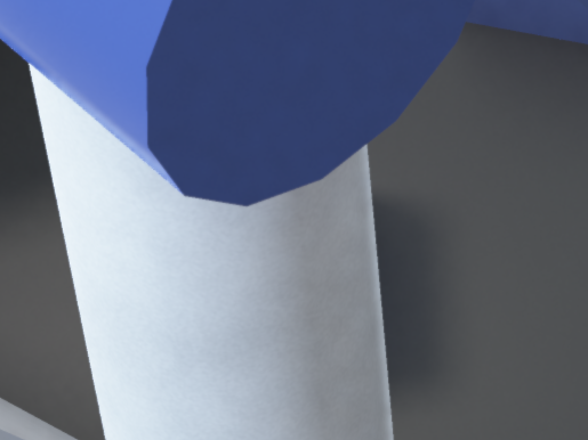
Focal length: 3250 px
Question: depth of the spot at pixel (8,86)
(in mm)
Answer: about 783 millimeters

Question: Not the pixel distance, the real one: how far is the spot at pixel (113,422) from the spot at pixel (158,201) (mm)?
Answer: about 66 millimeters

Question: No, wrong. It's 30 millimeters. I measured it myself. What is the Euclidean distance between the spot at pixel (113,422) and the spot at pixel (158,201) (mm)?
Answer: 30 millimeters

